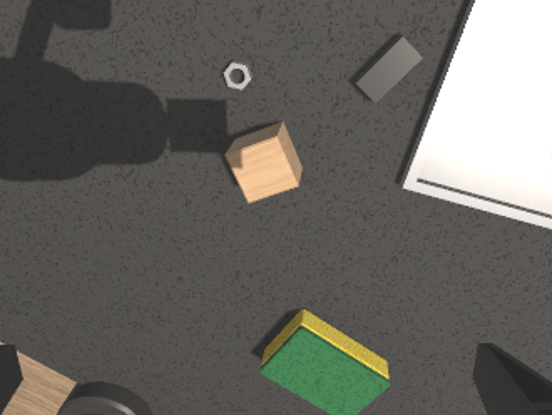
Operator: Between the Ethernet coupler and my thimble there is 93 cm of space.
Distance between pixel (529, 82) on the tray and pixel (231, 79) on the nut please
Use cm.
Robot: 19.4 cm.
